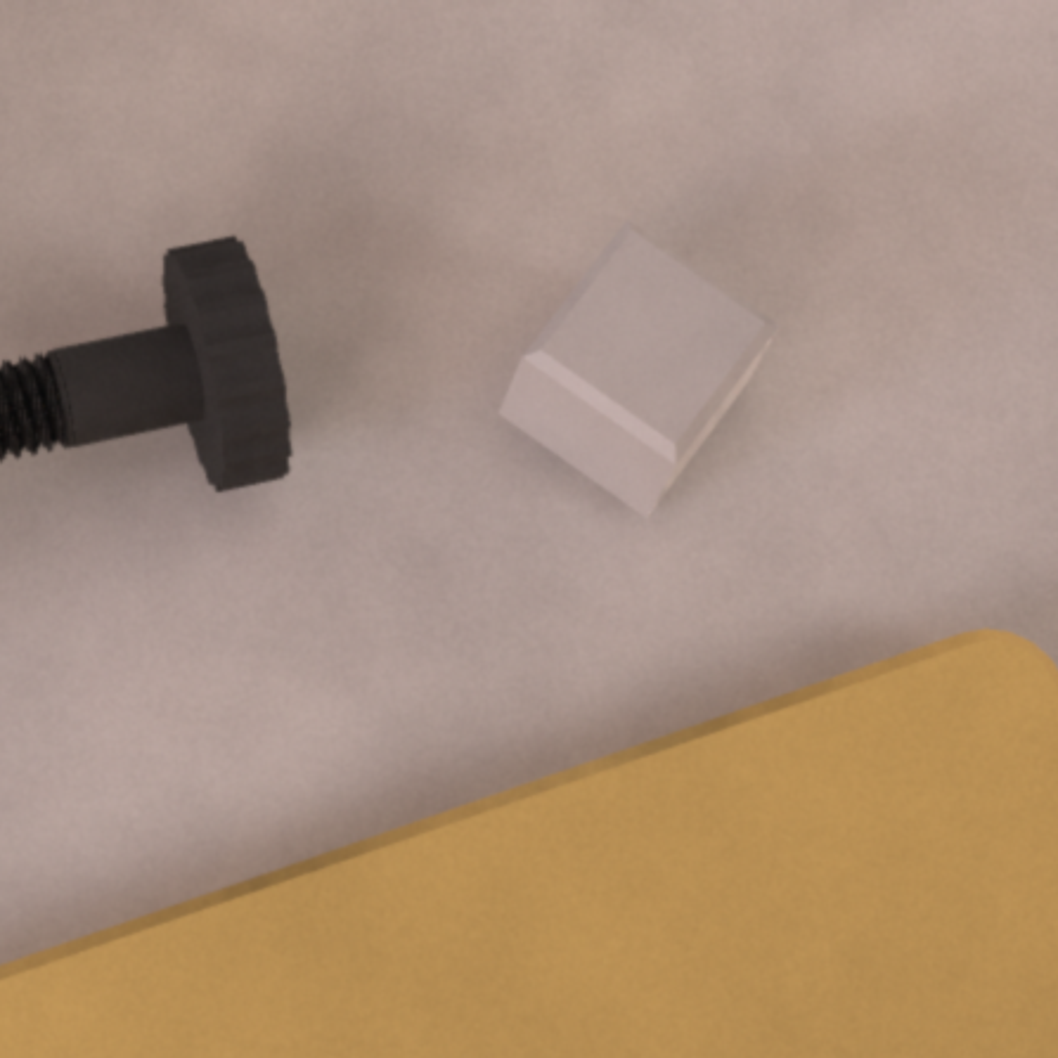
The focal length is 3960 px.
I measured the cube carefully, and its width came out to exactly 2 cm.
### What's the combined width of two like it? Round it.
4 cm

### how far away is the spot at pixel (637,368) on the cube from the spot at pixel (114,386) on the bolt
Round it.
~5 cm

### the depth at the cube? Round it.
~41 cm

